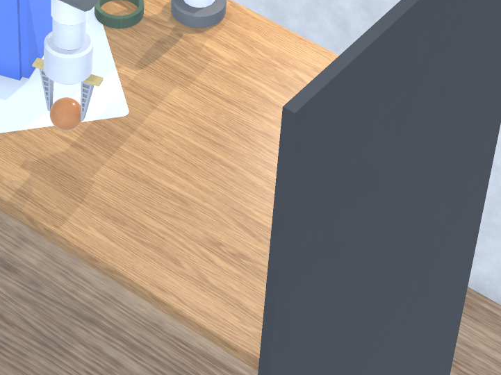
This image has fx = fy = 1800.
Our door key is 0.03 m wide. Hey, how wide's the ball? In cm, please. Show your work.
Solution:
Distance ≈ 302.5 cm
Edge pixels: (50, 114), (80, 113)
Apparent size = sqrt((80 - 50)^2 + (114 - 113)^2) = 30 px
Physical size = distance * apparent size / focal length = 302.5 * 30 / 1800 = 5.0 cm
